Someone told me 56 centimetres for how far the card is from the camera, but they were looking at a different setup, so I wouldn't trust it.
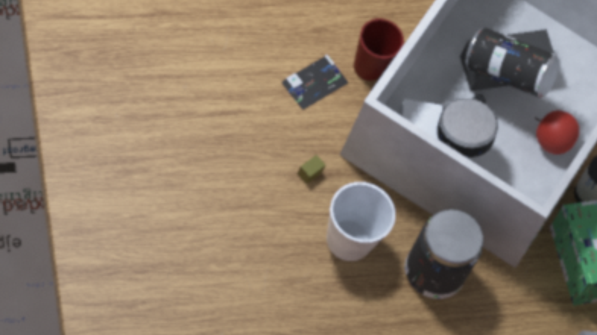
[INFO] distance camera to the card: 484 centimetres
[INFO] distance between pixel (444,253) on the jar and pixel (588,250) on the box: 23 centimetres
